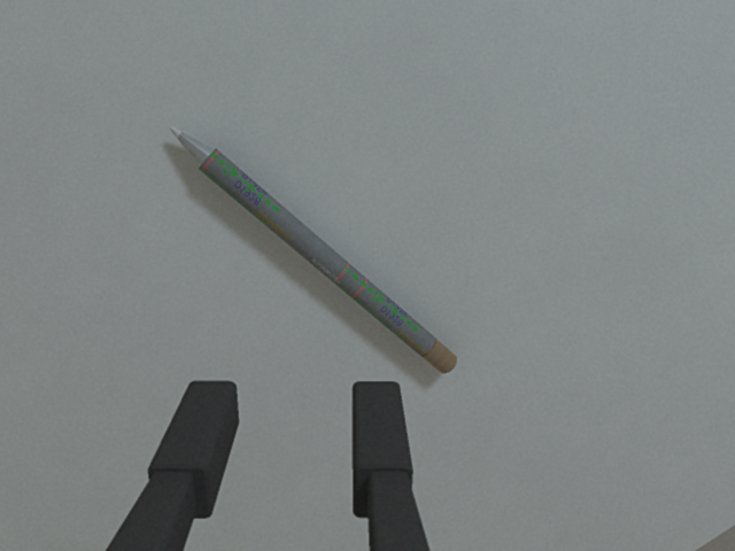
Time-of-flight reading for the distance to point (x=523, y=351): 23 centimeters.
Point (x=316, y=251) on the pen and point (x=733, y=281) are 16 centimeters apart.
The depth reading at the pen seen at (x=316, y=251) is 20.1 centimeters.
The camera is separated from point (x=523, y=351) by 23 centimeters.
